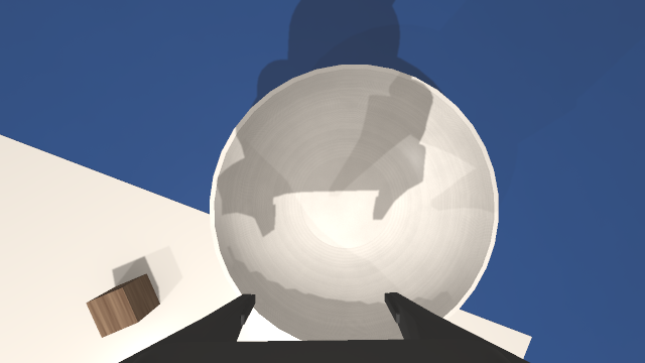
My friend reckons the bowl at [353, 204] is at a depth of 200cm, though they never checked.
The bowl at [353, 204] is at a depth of 22.3cm.
